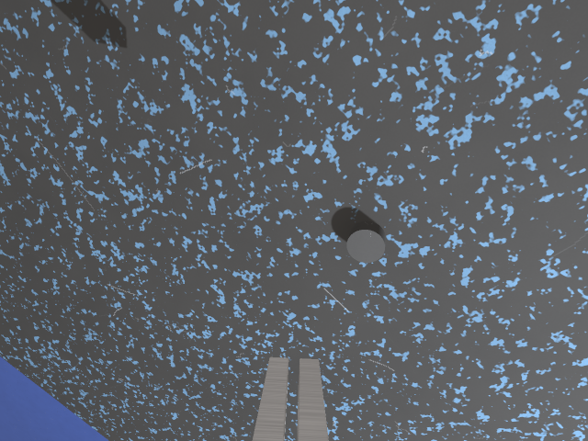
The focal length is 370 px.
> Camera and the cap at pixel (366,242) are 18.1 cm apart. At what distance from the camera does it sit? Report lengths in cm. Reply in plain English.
18.1 cm from the camera.
